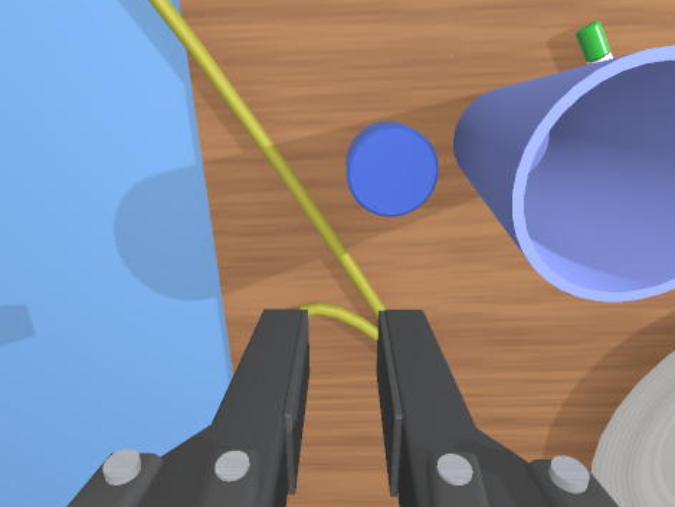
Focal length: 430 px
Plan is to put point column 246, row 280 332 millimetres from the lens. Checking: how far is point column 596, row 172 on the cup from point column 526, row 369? Roughly 130 millimetres in a straight line.
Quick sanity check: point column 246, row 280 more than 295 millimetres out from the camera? No.
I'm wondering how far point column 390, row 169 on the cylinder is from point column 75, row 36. Just about 151 millimetres.
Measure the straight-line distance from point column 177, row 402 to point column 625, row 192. Somewhere around 254 millimetres.
